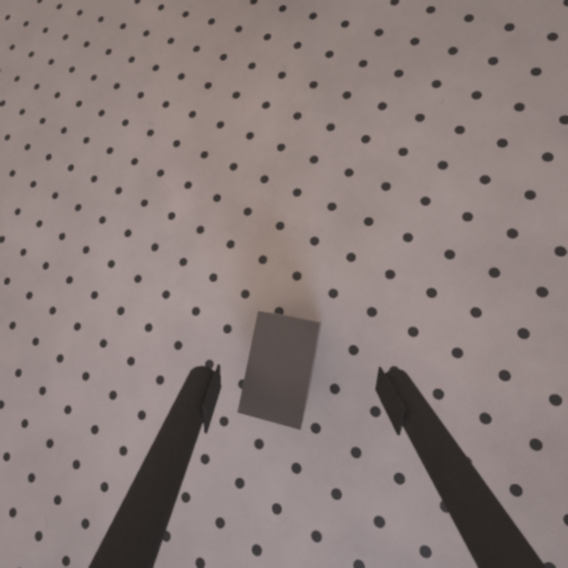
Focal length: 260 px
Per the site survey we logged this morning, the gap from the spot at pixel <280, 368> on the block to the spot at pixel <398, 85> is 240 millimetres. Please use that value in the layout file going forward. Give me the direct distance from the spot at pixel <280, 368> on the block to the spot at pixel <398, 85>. 240 millimetres
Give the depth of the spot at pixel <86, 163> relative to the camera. 256 millimetres
